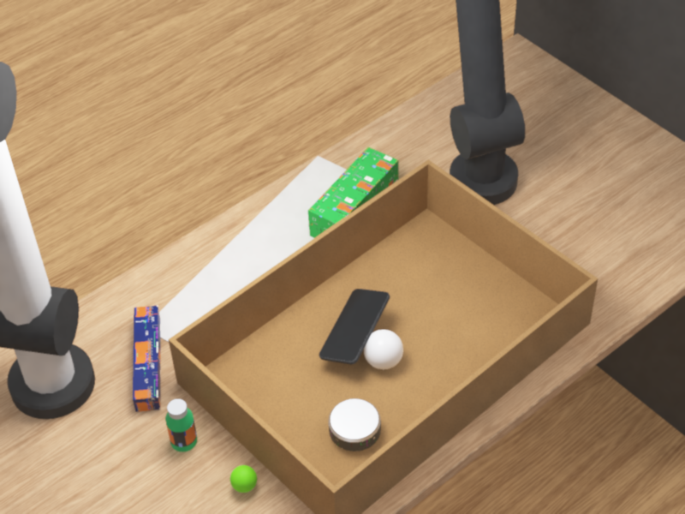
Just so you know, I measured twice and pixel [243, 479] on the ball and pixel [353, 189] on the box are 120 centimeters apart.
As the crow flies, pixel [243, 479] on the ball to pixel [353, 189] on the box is 120 centimeters.
